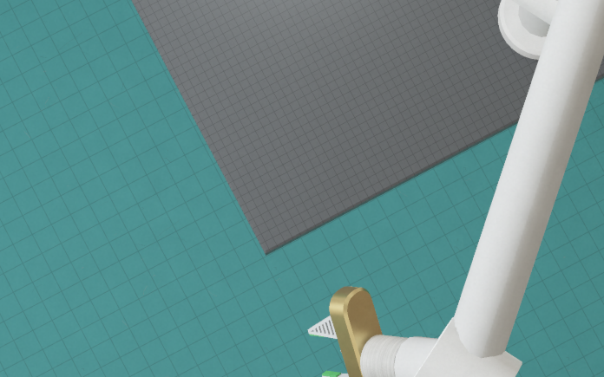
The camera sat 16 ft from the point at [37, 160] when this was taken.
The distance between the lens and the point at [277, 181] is 12 ft.
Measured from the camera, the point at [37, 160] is 16 ft away.
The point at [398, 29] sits 12 ft from the camera.
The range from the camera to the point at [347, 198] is 12 ft.
